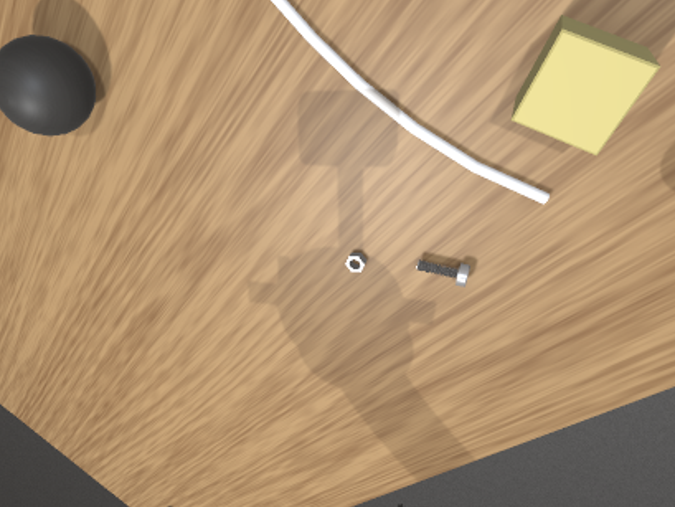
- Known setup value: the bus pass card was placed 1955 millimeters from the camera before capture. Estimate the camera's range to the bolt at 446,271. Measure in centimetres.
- 34.7 cm.
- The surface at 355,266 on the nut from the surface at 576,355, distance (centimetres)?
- 16.4 cm.
